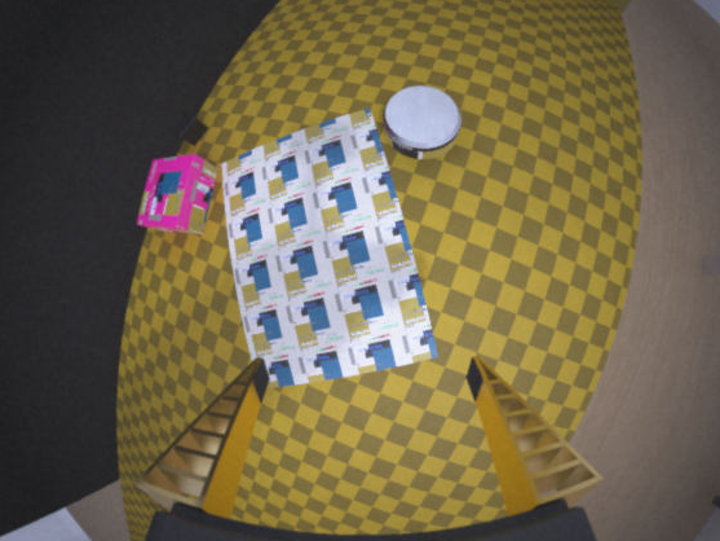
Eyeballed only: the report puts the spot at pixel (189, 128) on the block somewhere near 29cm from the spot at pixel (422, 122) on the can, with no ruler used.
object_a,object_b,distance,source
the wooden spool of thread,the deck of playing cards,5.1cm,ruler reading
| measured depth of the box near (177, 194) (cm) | 29.7 |
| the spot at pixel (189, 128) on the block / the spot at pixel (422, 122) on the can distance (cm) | 32 |
